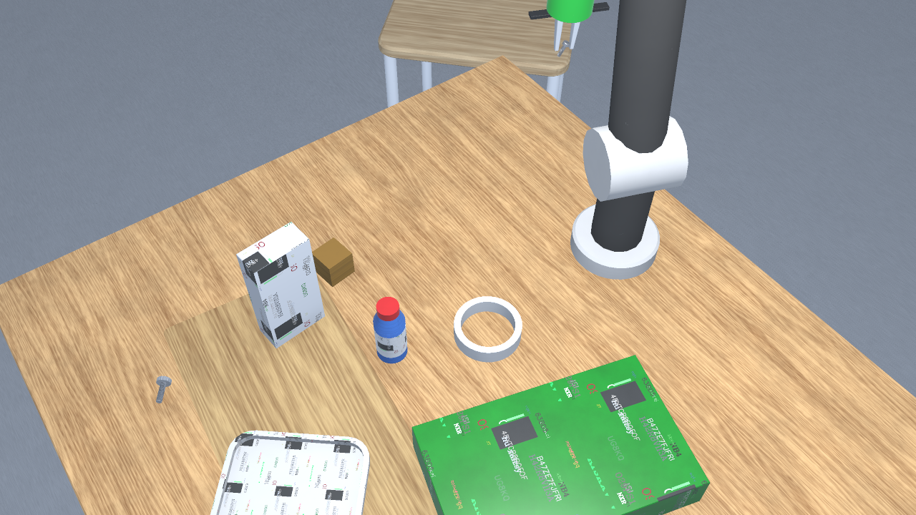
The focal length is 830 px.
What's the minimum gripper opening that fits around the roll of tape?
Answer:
3.7 inches
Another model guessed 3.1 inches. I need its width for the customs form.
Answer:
3.7 inches
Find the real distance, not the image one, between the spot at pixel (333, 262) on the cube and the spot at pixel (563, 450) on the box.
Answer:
16.9 inches
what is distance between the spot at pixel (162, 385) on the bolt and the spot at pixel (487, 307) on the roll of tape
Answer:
17.8 inches
